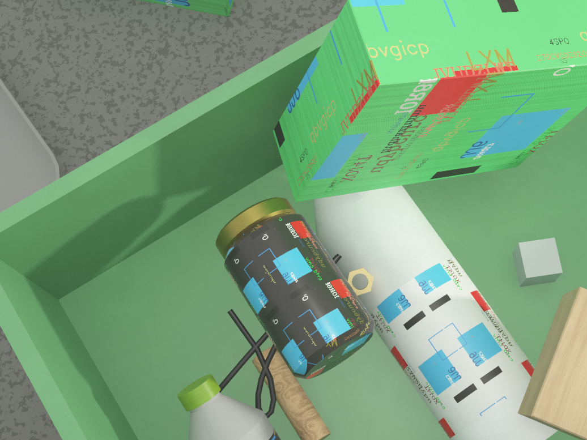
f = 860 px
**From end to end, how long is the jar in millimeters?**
Roughly 135 mm

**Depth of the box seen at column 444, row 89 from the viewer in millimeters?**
Roughly 556 mm

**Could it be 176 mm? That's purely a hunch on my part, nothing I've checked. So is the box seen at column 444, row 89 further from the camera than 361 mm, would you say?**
Yes

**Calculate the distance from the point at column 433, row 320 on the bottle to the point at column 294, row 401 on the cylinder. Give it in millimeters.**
Roughly 138 mm

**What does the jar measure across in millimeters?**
Roughly 70 mm

